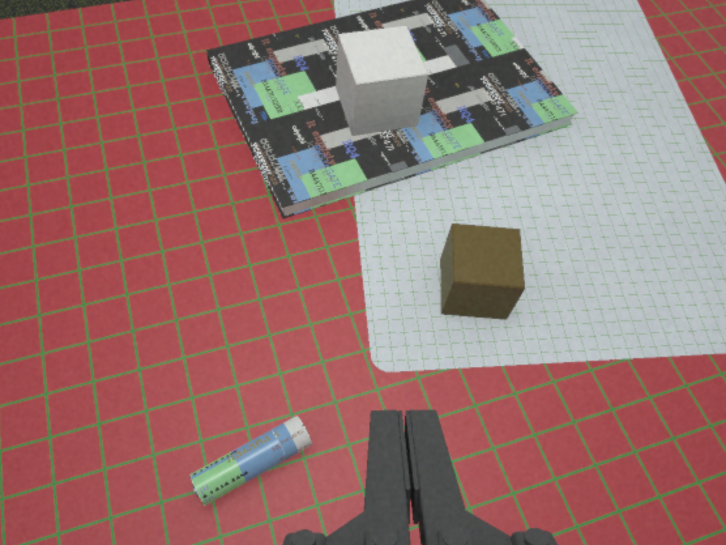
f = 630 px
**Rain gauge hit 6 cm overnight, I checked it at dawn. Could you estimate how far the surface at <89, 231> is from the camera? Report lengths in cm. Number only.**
42.2

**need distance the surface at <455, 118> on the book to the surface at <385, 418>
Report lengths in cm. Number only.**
36.3

